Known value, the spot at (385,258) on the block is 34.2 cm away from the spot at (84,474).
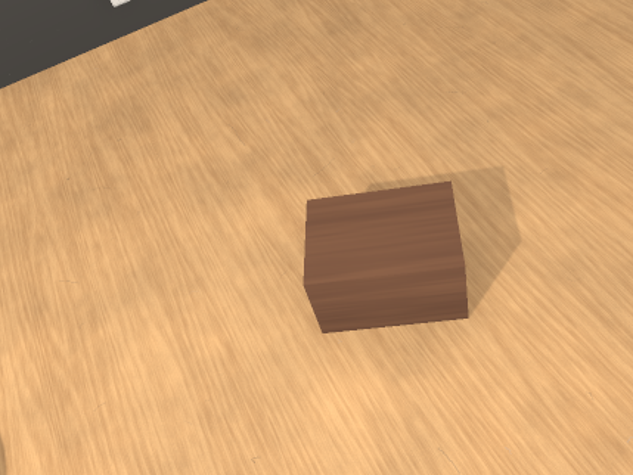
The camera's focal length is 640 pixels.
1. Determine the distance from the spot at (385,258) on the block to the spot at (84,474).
The direct distance between the spot at (385,258) on the block and the spot at (84,474) works out to 34.2 cm.
